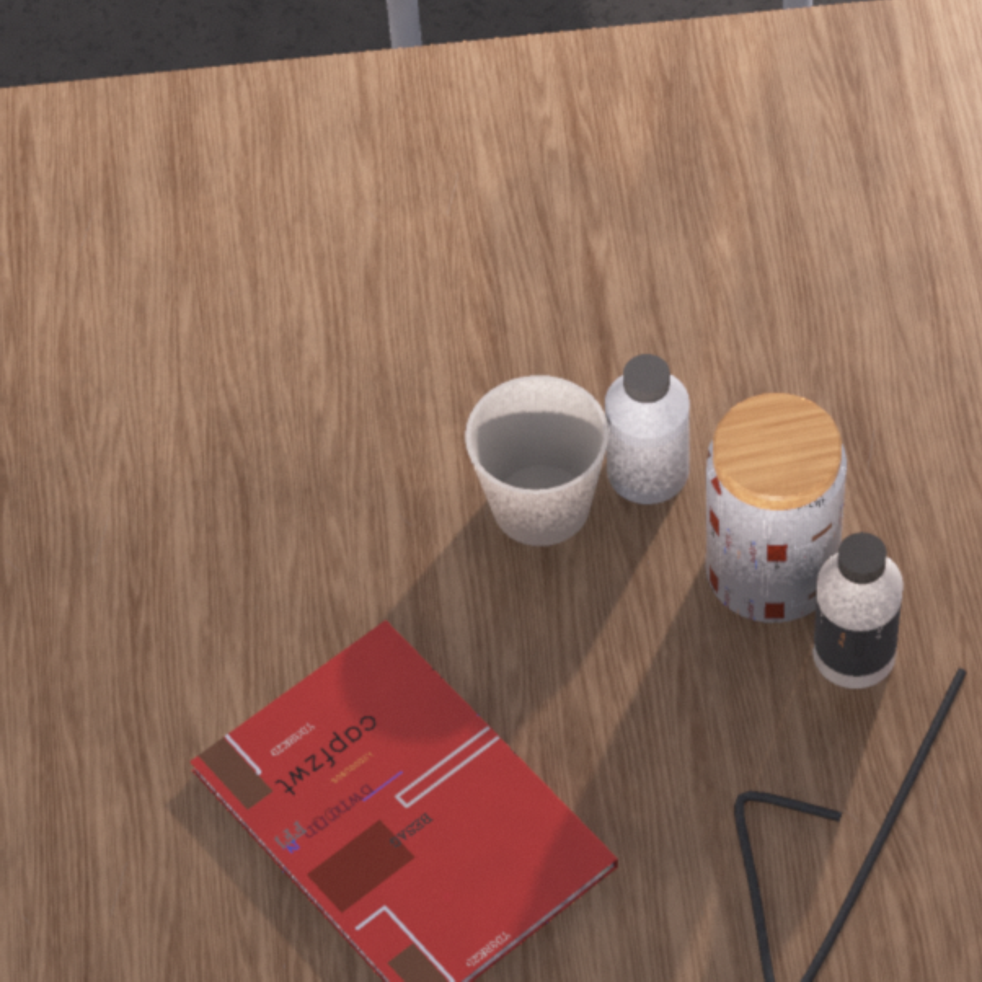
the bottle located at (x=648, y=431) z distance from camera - 222 centimetres
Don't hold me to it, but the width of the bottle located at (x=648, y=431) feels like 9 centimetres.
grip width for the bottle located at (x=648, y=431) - 5 centimetres
